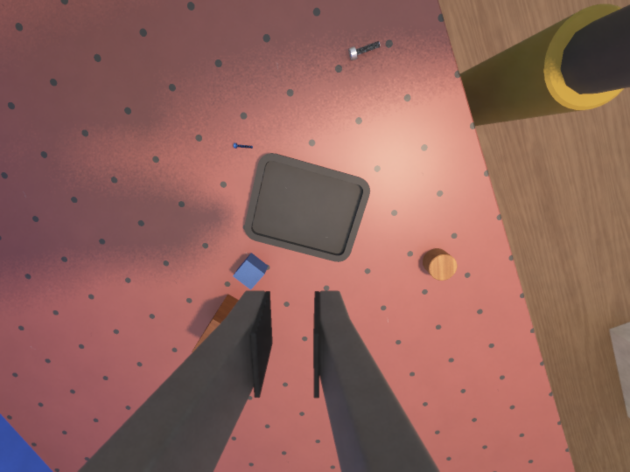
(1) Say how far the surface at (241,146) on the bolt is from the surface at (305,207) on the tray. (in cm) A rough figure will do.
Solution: 9 cm or so.
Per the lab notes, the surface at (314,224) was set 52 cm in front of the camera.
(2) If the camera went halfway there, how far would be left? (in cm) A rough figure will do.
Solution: It works out to 26 cm.
